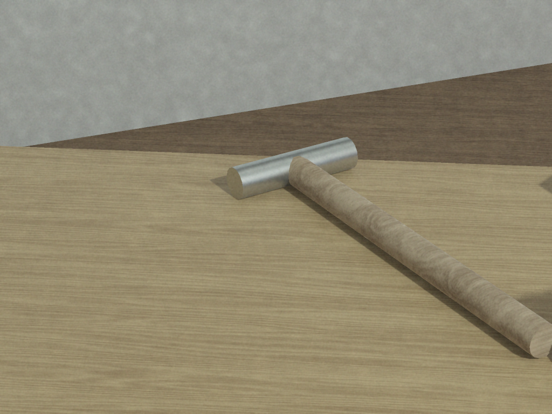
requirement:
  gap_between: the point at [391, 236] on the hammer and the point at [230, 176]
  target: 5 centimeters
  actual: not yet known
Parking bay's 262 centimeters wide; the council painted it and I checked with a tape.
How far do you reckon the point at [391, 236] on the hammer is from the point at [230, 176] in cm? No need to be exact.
17 centimeters
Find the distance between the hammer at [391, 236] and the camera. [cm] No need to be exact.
121 centimeters
